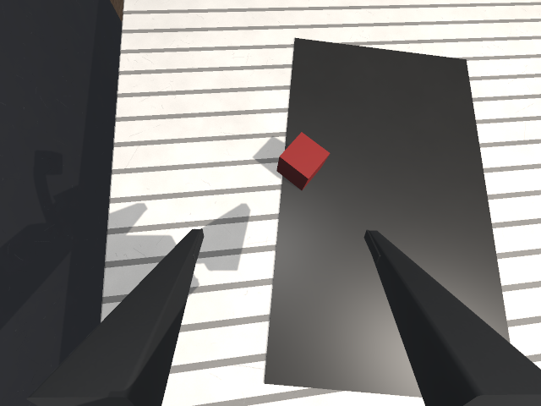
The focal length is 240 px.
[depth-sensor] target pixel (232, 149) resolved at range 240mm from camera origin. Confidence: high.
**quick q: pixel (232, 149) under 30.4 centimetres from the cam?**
Yes.

